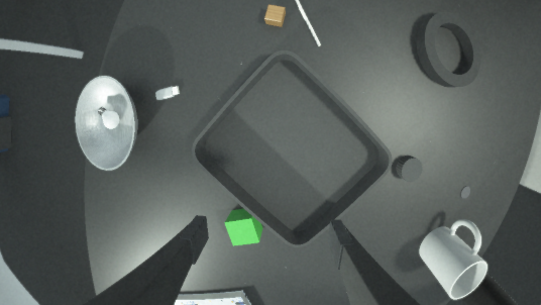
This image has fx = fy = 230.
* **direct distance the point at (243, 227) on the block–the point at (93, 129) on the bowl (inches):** 11.7
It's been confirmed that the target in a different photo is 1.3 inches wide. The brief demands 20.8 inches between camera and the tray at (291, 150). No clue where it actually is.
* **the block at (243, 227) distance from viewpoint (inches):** 11.4
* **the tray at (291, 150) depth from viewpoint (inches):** 11.7
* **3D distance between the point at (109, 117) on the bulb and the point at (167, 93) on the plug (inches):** 4.1
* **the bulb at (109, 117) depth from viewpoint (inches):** 11.4
